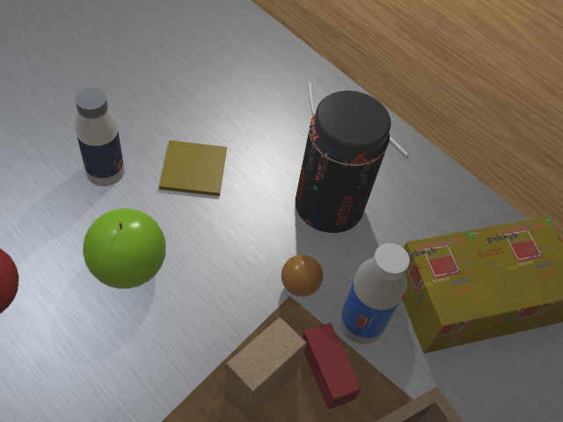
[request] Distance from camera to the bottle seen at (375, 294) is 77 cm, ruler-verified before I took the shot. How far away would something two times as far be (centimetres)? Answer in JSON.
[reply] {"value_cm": 154}
